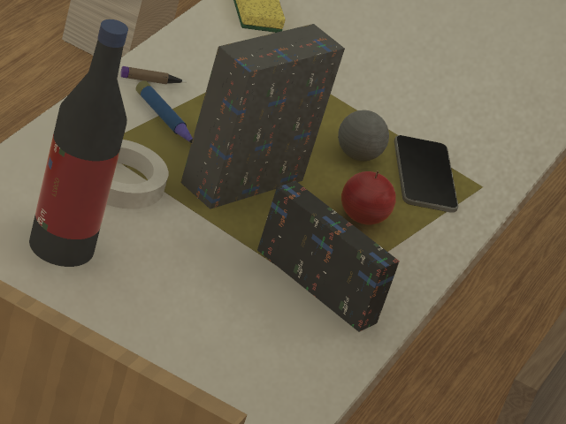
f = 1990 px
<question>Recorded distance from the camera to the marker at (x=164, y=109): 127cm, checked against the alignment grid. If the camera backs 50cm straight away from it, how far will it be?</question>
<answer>177cm</answer>
